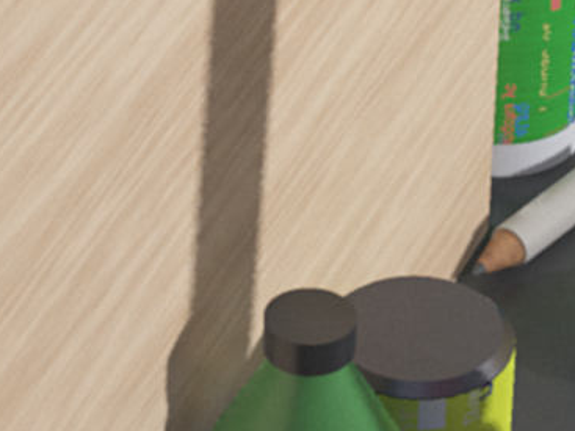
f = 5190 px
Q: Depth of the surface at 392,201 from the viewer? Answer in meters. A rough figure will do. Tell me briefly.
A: 1.9 m.
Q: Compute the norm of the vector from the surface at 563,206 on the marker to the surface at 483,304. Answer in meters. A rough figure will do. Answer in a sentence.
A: My estimate is 0.2 m.
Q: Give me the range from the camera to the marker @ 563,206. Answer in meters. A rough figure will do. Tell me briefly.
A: Maybe 2 m.
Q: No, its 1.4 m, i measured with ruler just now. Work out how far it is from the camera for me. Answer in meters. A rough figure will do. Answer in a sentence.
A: The answer is 1.4 m.
